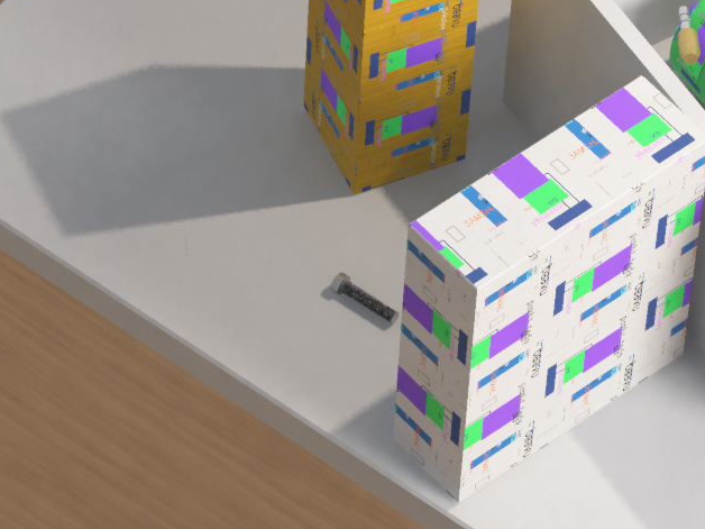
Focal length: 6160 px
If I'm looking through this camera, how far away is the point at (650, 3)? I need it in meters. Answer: The camera is 3.67 m from the point at (650, 3).
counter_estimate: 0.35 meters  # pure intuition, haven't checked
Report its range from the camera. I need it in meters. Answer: It's roughly 3.67 m from the lens.
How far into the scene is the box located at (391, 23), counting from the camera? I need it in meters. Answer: Depth: 3.52 m.
